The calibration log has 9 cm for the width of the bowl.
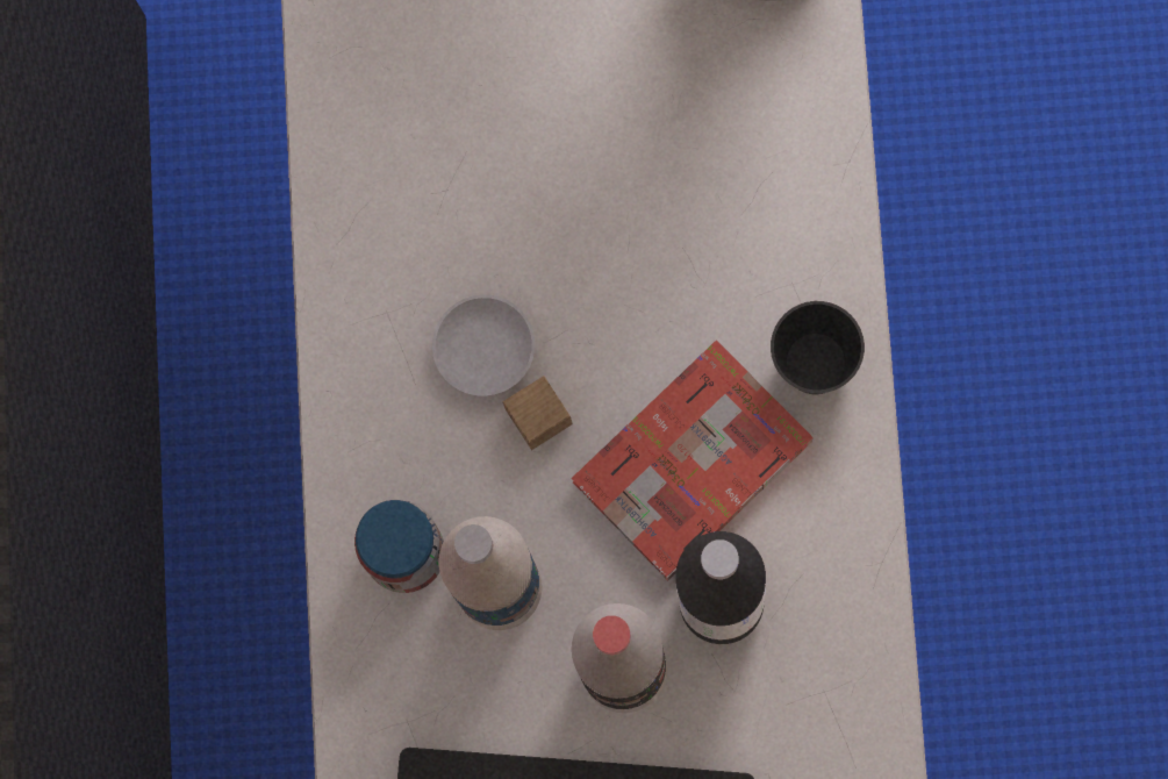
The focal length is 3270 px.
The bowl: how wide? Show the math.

Actual size ≈ 9.0 cm (your figure)
So the width is 9.0 cm.
